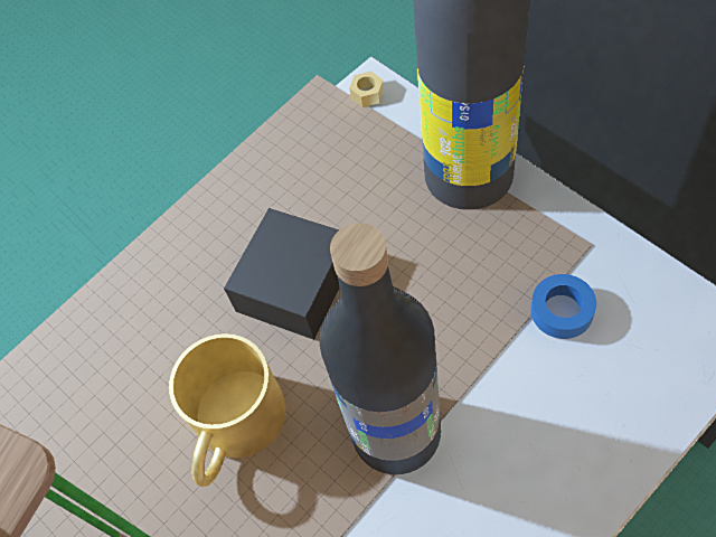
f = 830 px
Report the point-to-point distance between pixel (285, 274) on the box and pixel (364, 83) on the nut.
About 26.6 cm apart.
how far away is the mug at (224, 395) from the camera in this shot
The mug at (224, 395) sits about 73.3 cm away.
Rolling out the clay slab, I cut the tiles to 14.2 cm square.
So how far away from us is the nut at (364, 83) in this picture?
Approximately 89.2 cm.
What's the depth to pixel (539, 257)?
77.2 cm.
